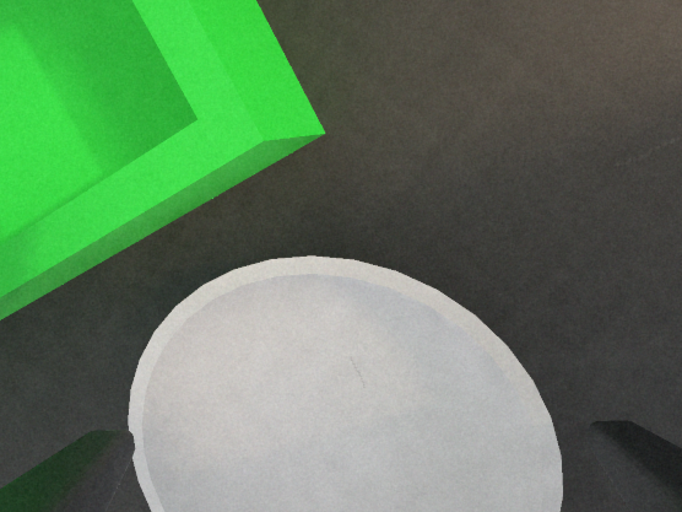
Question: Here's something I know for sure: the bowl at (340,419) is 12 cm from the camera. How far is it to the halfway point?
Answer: 6 cm

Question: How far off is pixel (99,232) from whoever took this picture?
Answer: around 8.6 cm

